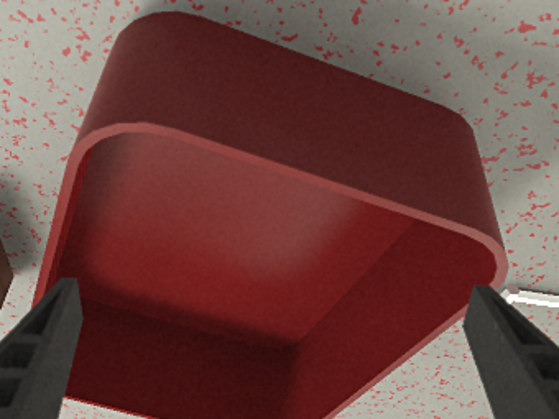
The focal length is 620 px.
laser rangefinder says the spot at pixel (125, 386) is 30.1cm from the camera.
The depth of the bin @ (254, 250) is 28.2cm.
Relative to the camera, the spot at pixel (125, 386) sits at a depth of 30.1cm.
